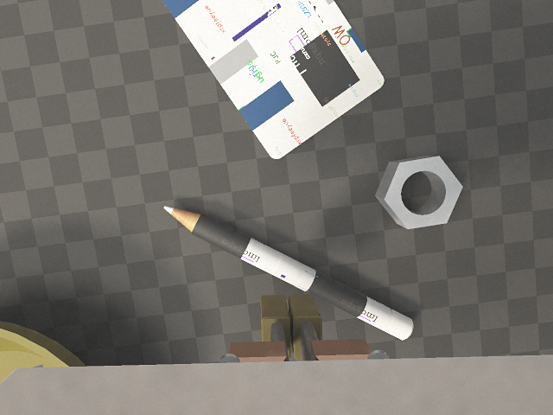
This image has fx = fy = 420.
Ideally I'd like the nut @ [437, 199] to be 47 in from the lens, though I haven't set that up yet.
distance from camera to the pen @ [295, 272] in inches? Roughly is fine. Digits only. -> 7
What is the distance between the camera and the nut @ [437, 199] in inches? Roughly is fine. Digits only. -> 7
